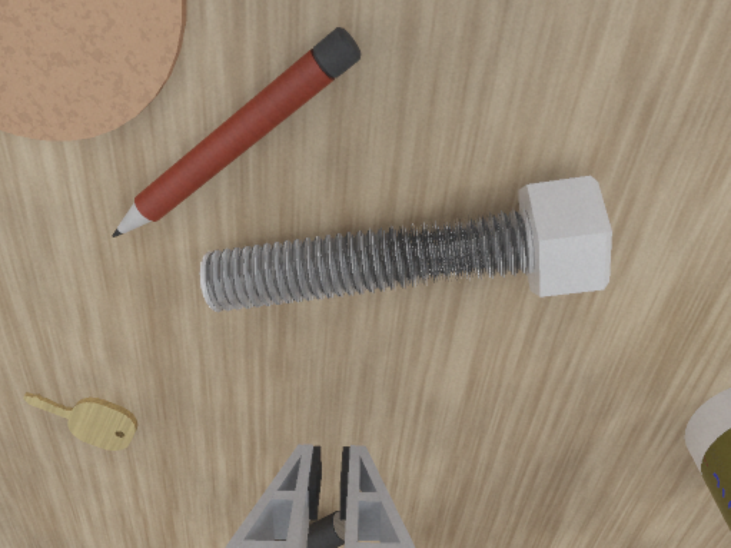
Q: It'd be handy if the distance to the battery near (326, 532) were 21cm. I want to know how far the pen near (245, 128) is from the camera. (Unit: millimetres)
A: Roughly 160 mm.
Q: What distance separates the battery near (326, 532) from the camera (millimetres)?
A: Roughly 259 mm.
